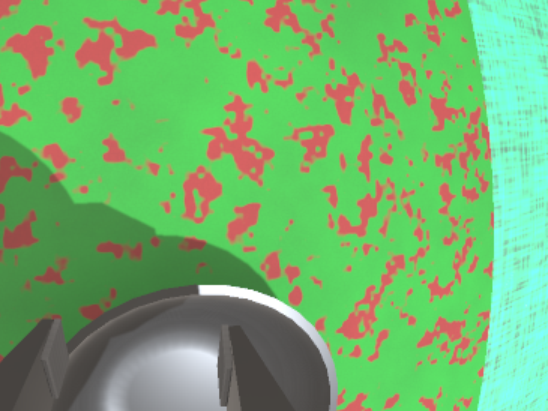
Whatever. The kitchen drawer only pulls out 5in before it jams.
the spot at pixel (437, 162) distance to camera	7in
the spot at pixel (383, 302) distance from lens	7in
